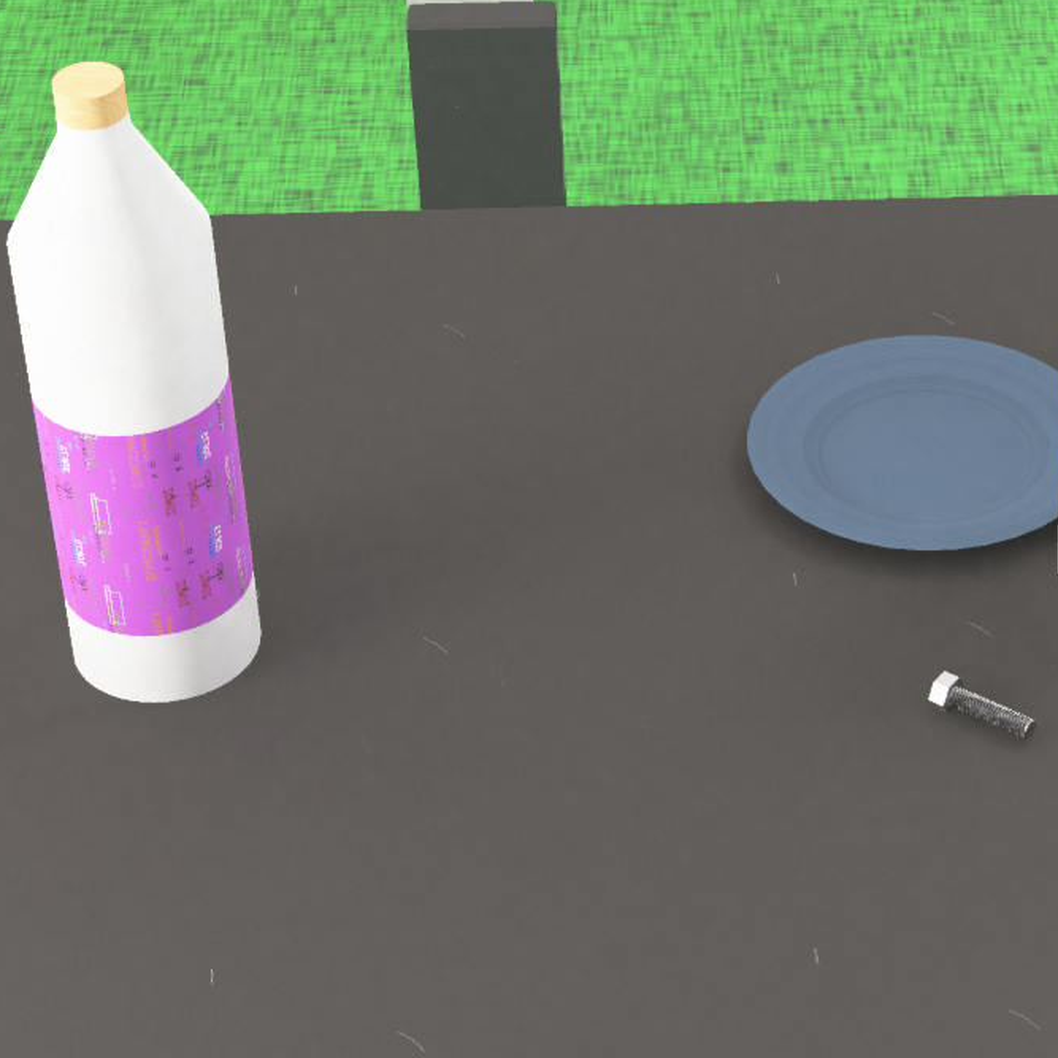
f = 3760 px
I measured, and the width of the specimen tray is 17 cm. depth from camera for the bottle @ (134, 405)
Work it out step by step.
True size ≈ 8.6 cm
Edge pixels: (32, 395), (227, 367)
Apparent size = √((227 − 32)² + (395 − 367)²) = 197 px
Depth = focal length × true size / apparent size = 3760 × 8.6 / 197 = 164.1 cm
